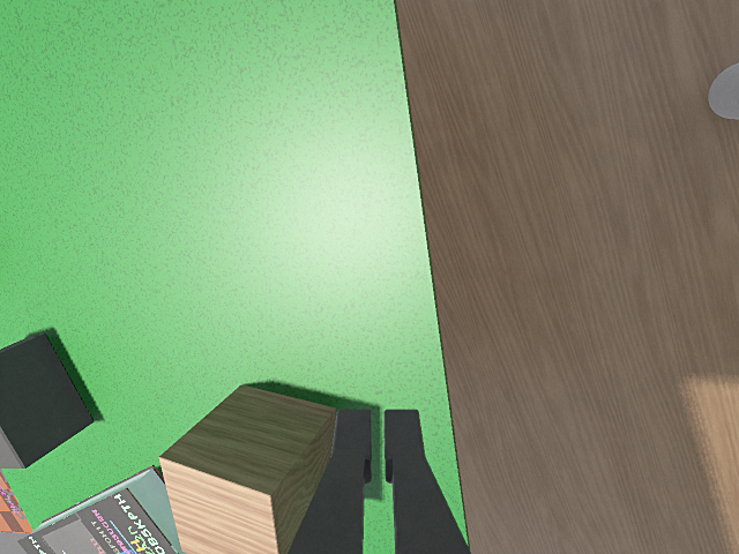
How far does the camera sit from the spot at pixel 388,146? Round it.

It's 0.16 m away.

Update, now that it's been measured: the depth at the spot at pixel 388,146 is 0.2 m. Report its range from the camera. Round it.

0.2 m.

